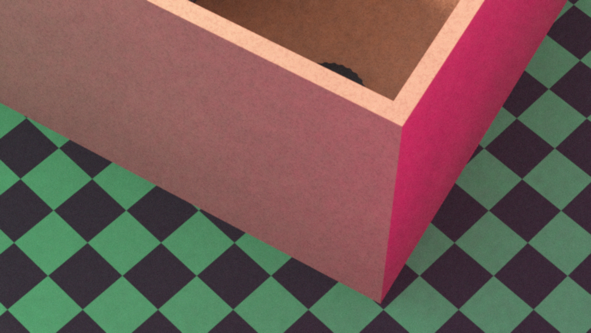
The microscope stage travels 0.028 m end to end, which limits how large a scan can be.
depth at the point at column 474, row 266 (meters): 0.795
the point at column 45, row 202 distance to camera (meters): 0.812
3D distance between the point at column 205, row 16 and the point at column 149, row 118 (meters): 0.108
